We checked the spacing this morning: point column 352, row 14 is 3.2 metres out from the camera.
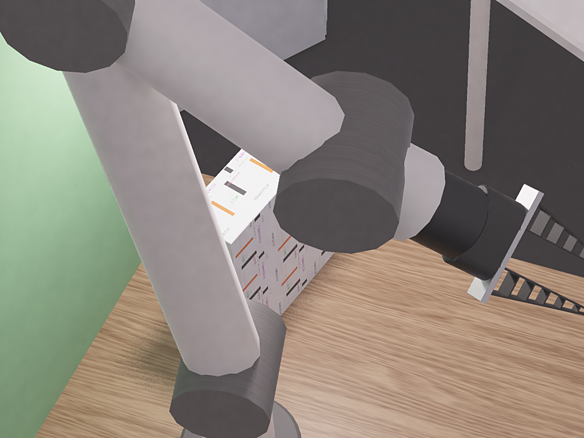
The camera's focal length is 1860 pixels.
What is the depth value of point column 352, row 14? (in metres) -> 3.2 metres
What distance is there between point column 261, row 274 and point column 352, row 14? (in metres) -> 1.37 metres
